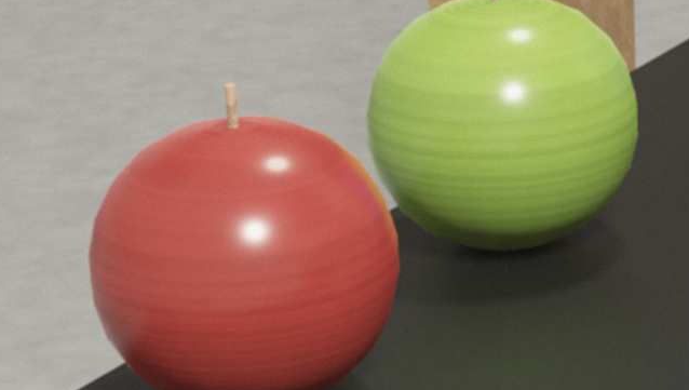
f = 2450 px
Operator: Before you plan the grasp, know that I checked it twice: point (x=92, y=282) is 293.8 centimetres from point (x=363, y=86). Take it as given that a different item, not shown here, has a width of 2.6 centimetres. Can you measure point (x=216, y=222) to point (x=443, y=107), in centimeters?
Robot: Straight line: 9.6 centimetres.
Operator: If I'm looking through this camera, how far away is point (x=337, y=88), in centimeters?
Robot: Depth: 340.6 centimetres.
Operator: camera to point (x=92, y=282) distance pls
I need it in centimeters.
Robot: That's 47.1 centimetres.
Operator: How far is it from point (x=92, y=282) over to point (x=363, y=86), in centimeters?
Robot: You said it's 293.8 centimetres.
